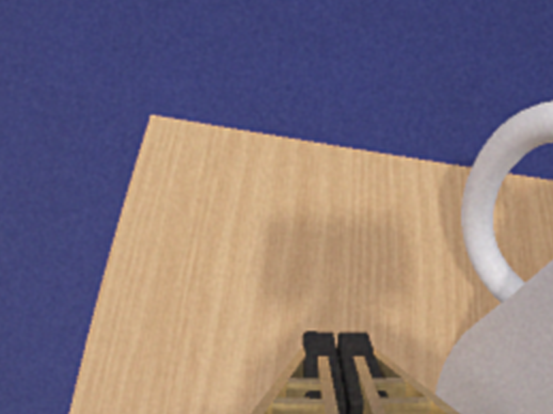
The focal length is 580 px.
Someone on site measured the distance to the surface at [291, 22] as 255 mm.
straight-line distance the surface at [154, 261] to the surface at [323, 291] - 56 mm
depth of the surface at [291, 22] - 255 mm
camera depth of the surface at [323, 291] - 191 mm
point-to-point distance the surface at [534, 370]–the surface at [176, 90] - 169 mm
